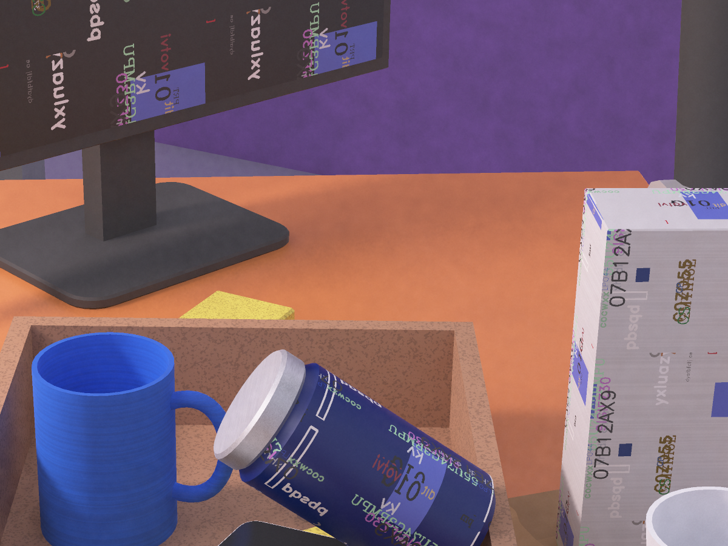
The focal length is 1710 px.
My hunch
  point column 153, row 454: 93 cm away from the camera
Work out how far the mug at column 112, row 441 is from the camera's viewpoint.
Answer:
About 95.9 cm.
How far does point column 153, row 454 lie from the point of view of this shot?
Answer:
About 97.8 cm.
